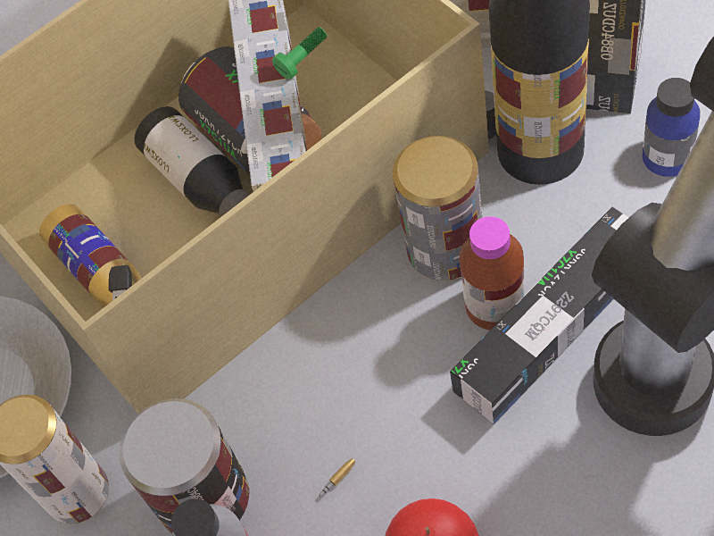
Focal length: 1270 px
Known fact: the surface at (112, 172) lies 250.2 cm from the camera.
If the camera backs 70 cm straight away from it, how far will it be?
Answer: That comes to 320.2 cm.
